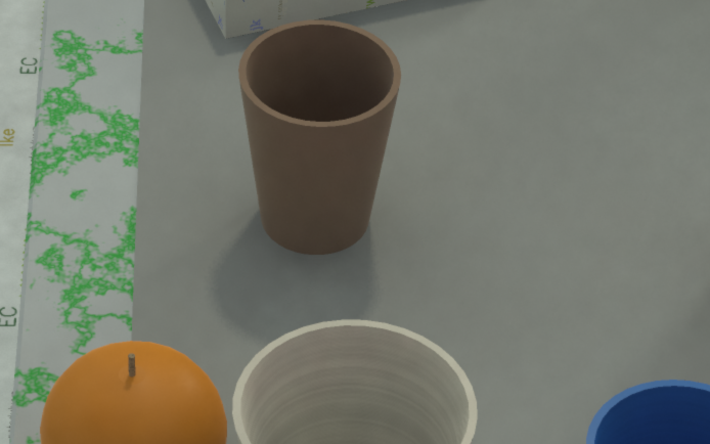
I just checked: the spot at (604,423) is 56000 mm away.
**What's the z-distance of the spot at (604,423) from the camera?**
That 56000 mm doesn't fit this picture. I'd estimate 967 mm.

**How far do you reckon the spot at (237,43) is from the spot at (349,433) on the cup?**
269 mm

